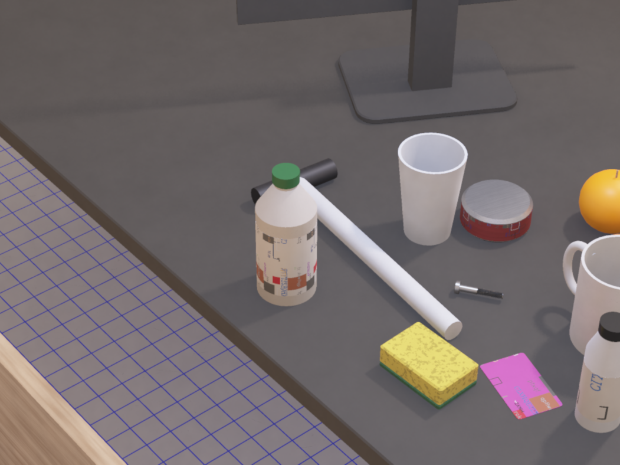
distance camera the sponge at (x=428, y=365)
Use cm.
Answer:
154
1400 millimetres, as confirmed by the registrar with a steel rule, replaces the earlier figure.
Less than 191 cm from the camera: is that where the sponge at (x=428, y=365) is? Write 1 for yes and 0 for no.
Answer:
1
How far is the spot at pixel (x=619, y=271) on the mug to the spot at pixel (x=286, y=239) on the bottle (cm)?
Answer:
33
